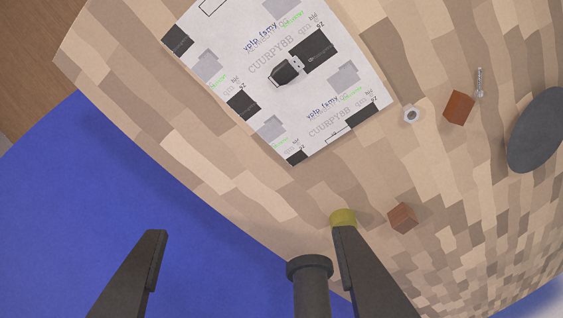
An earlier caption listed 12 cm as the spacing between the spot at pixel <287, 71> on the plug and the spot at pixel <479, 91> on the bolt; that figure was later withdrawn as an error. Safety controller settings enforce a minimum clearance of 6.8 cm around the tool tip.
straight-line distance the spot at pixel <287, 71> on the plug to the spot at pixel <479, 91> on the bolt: 23.6 cm.
